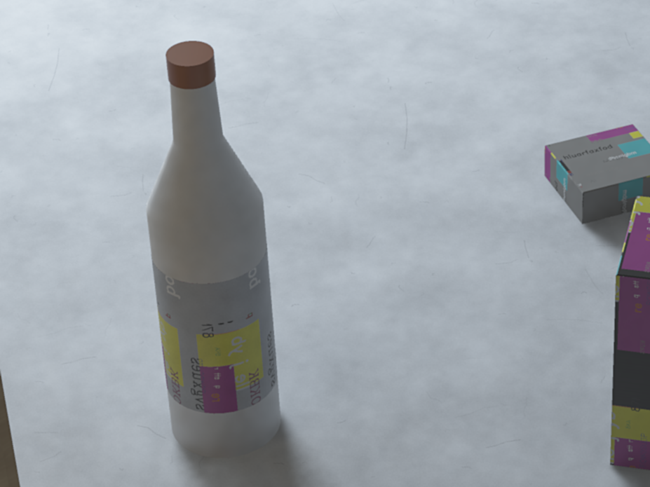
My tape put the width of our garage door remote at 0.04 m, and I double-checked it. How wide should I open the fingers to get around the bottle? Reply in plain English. In reality, the bottle is 0.07 m wide.
